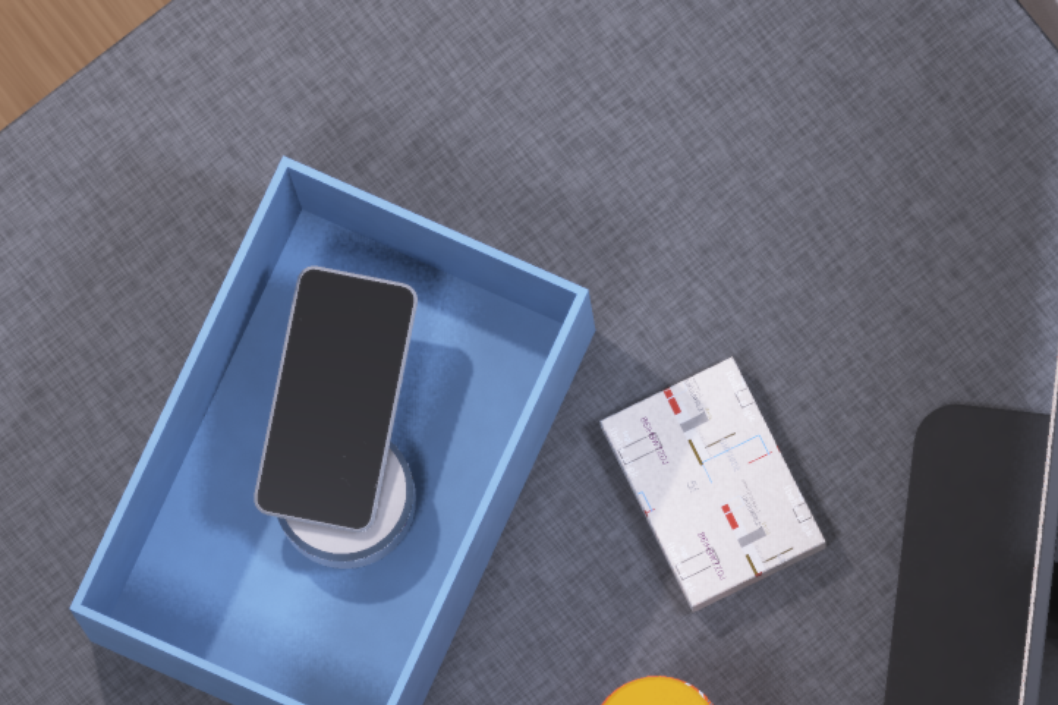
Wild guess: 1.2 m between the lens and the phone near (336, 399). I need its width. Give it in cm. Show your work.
Distance ~ 433.2 cm
Endpoints: (275, 387), (394, 411)
Span in the image = sqrt((394 - 275)**2 + (411 - 387)**2) = 121 px
Focal length ~ 7200 px
Real span = distance * span in the image / focal length = 433.2 * 121 / 7200 = 7.3 cm
